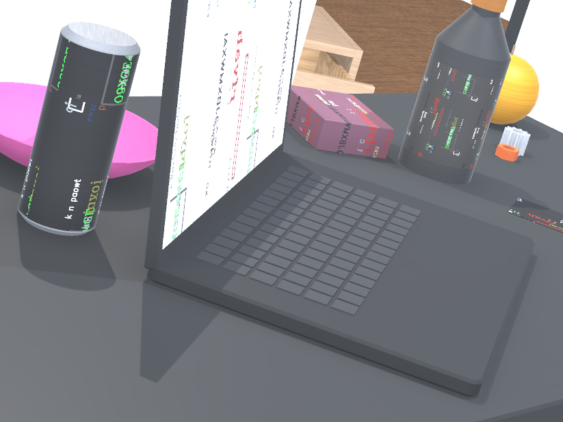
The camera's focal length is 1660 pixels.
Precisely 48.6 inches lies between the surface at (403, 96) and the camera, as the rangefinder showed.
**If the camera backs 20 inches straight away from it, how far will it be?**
68.6 inches

